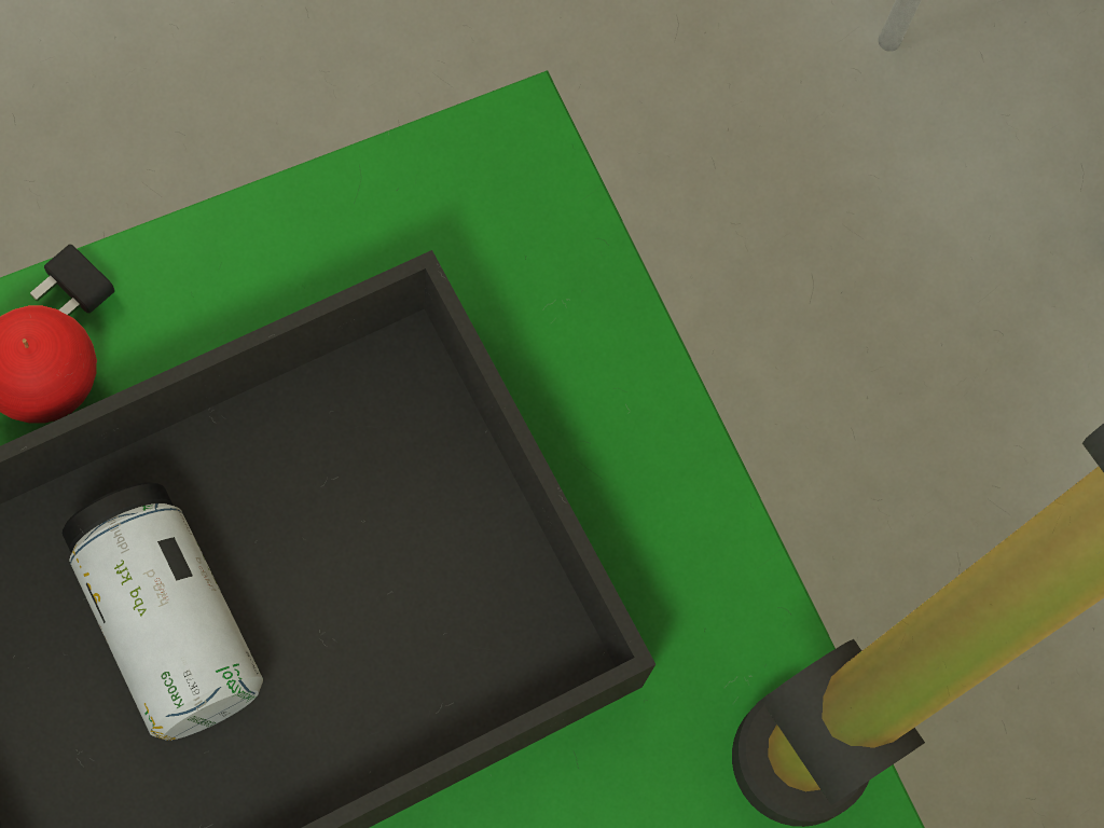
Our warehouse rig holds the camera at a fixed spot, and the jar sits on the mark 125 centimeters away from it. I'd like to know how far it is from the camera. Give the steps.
Distance from the camera = 125.0 cm (your figure)
So the depth is 125.0 cm.
